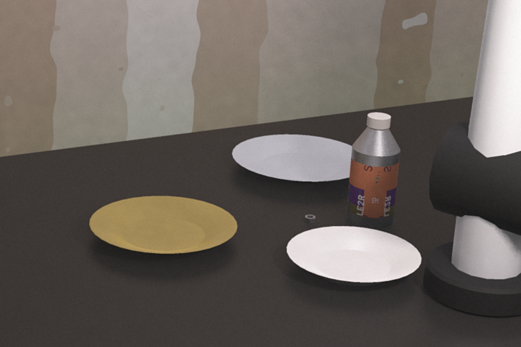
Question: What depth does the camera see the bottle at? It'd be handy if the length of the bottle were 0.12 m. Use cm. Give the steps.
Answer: Actual span ≈ 15.0 cm
Edges: (368, 228), (379, 112)
Span in pixels = √((379 - 368)² + (228 - 112)²) = 117 px
Focal length ≈ 1250 px
Distance from the camera = focal length · actual span / span in pixels = 1250 · 15.0 / 117 = 160.3 cm
